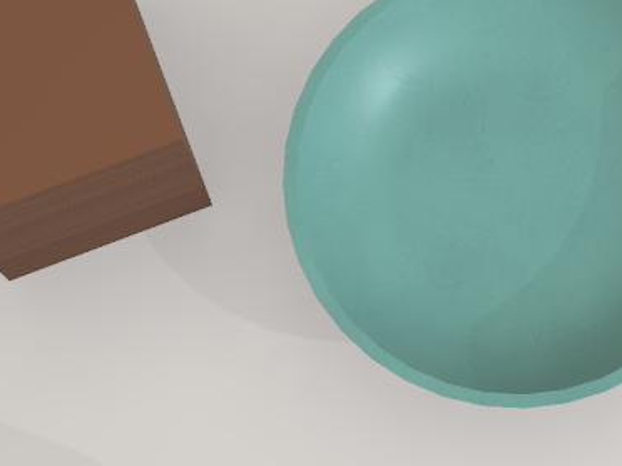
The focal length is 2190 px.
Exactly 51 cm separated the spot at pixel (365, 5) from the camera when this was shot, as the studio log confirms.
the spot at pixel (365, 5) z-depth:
51 cm.
